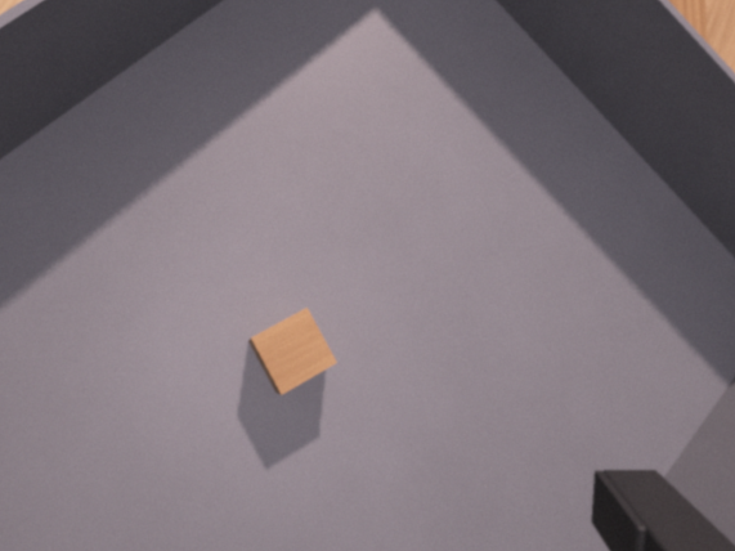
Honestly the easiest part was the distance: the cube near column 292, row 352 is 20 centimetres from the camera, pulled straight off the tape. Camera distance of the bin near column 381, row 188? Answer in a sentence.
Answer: The depth is 24.1 centimetres.
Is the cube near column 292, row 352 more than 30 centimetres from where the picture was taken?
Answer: Nope.
